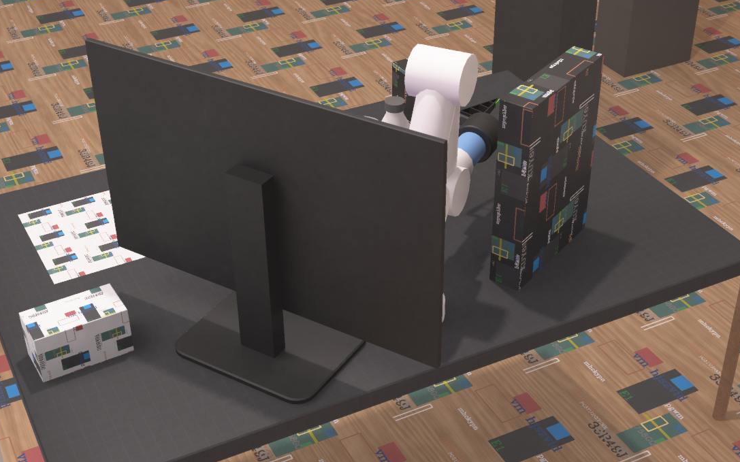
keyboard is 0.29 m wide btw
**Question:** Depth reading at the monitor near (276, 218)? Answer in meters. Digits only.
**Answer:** 1.41

